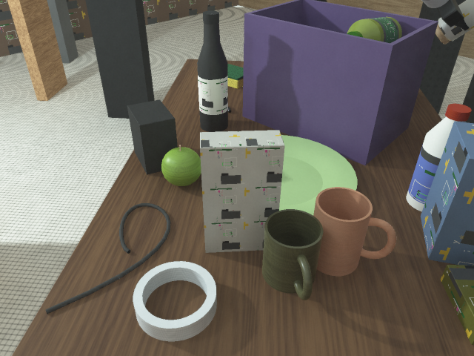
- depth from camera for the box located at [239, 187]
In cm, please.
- 49.2 centimetres
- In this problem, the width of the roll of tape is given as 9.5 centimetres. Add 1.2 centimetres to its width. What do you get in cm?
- 10.7 centimetres
